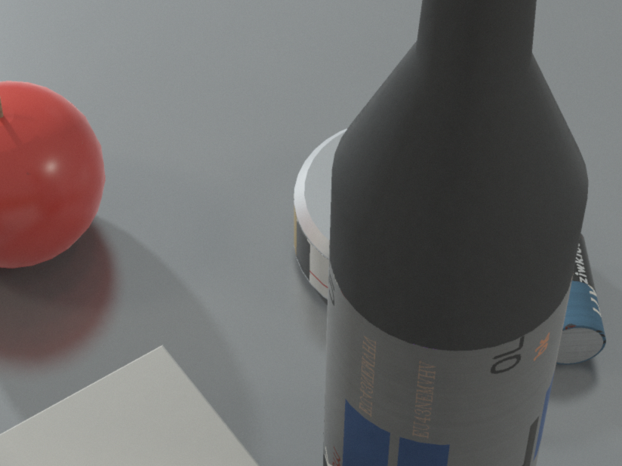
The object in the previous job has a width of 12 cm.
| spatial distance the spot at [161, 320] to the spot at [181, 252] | 4 cm. |
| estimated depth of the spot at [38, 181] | 72 cm. |
